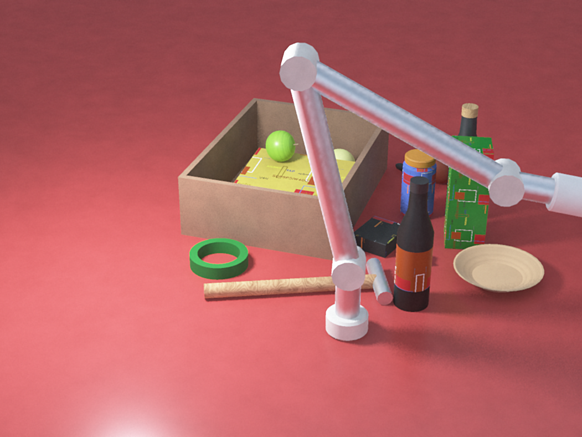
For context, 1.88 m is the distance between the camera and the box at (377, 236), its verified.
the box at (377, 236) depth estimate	1.88 m
